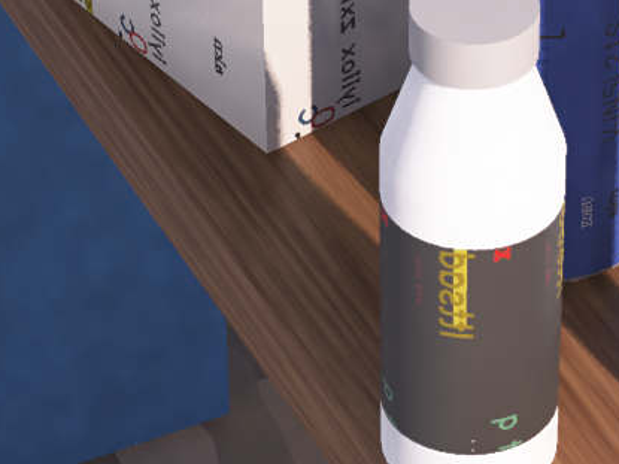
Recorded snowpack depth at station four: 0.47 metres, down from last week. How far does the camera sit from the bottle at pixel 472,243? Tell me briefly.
It's 0.967 metres away.
